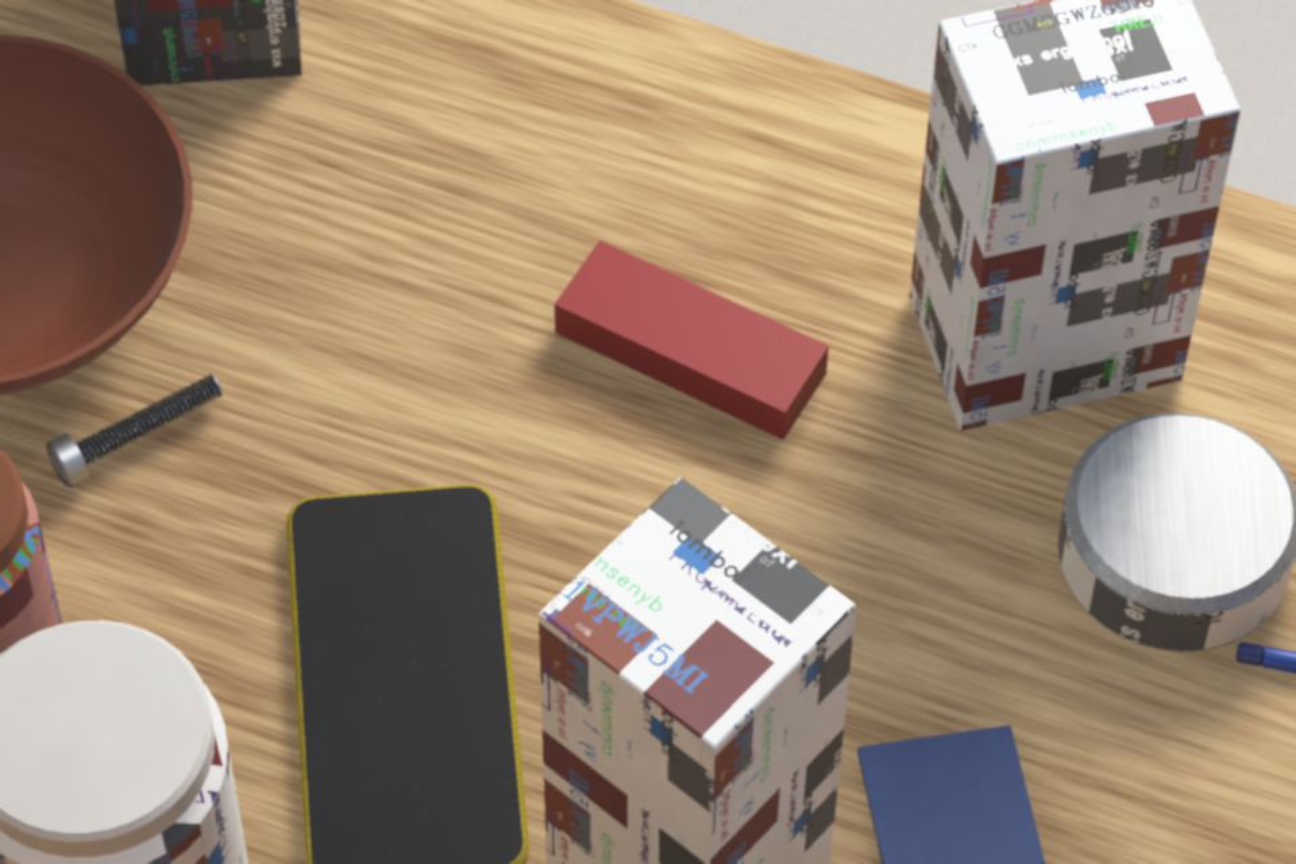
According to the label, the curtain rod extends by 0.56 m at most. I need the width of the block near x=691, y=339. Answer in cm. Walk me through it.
Distance from the camera ≈ 146.2 cm
Edge pixels: (669, 385), (712, 292)
Apparent size = √((712 − 669)² + (385 − 292)²) = 102 px
Focal length ≈ 3900 px
Real size = distance from the camera × apparent size ÷ focal length = 146.2 × 102 ÷ 3900 = 3.8 cm
